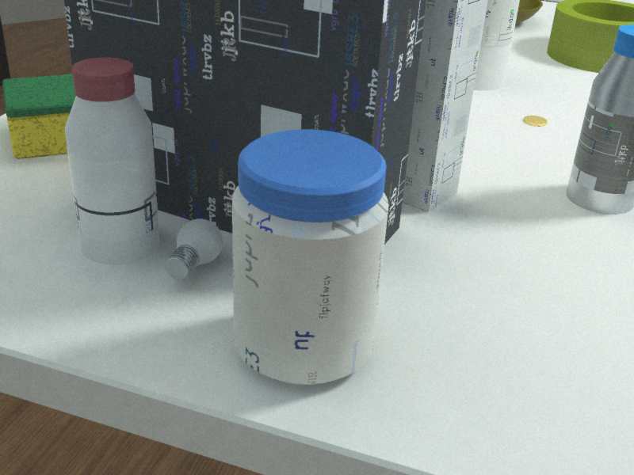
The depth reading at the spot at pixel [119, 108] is 38.2 cm.
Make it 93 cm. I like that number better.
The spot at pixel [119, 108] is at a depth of 38.2 cm.
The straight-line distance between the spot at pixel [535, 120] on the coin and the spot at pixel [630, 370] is 31.3 cm.
